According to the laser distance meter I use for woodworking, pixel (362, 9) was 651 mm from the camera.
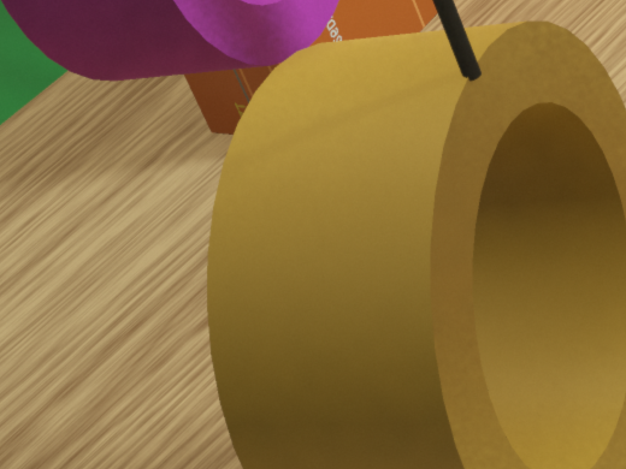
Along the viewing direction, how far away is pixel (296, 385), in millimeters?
~341 mm.
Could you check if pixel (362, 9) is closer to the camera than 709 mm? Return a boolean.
True
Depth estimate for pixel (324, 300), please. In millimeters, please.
~336 mm.
